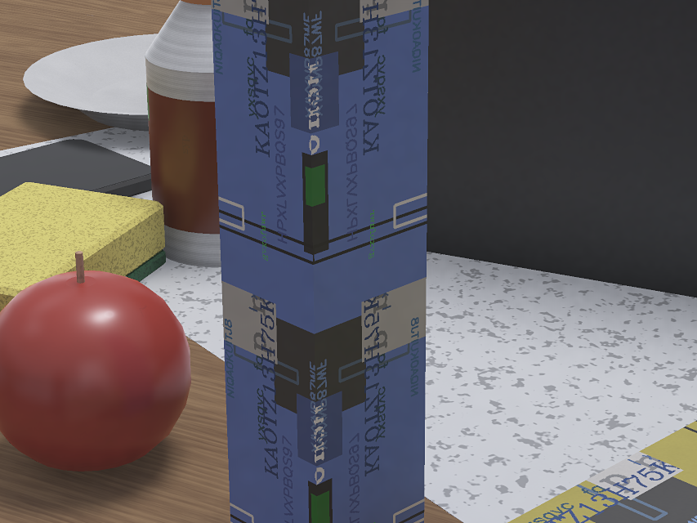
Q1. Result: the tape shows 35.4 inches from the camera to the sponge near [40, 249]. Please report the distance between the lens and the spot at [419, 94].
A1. 25 inches.

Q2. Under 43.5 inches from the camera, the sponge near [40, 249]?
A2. Yes.

